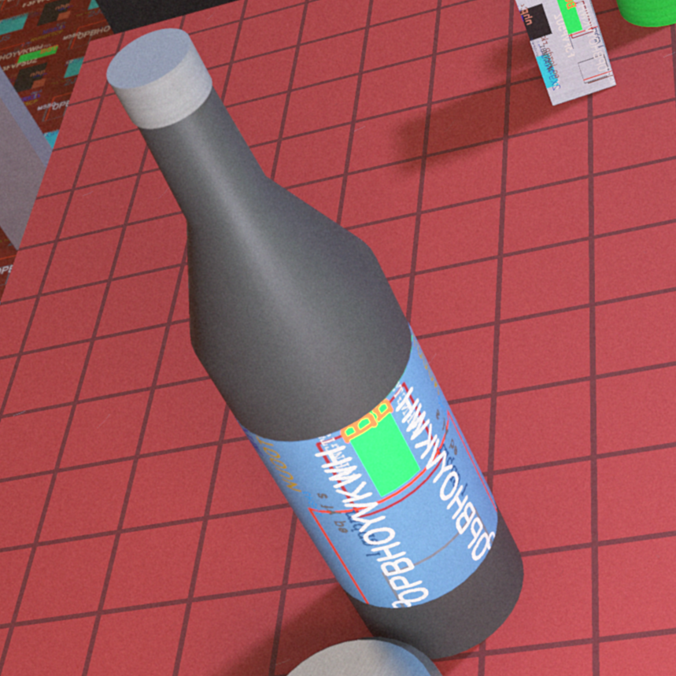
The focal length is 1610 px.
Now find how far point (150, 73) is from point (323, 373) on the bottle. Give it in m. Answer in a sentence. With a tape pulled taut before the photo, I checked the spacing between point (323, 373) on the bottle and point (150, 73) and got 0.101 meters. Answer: The 3D distance between point (323, 373) on the bottle and point (150, 73) comes to 0.101 meters.
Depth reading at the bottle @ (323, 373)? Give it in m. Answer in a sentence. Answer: The scene depth at the bottle @ (323, 373) is 0.458 meters.
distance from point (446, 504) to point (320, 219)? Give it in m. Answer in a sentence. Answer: The segment joining point (446, 504) and point (320, 219) has a length of 0.108 meters.
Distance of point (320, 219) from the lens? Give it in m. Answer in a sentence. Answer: Seen from the camera, point (320, 219) lies at a depth of 0.461 meters.
